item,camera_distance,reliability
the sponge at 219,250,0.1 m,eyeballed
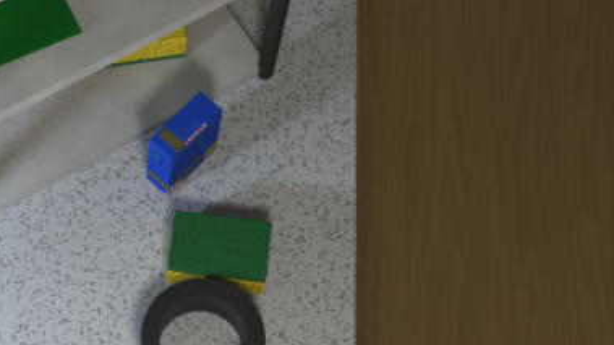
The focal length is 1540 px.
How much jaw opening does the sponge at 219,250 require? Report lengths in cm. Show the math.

Depth ≈ 136.3 cm
Opposite edges: (216, 277), (224, 216)
Apparent span = √((224 − 216)² + (277 − 216)²) = 62 px
Actual span = depth × apparent span / focal length = 136.3 × 62 / 1540 = 5.5 cm
